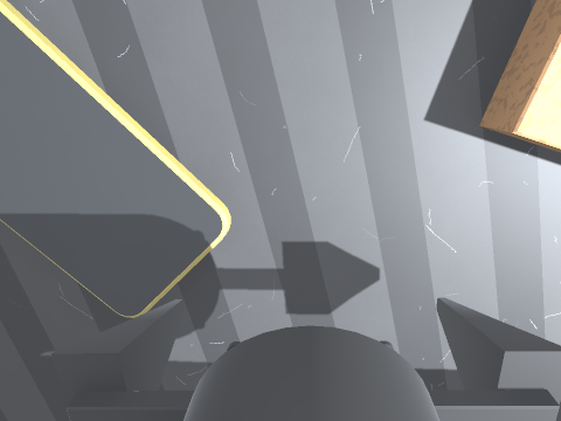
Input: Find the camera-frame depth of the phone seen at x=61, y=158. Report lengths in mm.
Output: 152 mm.
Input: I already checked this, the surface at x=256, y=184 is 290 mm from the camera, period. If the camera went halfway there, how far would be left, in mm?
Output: 145 mm.
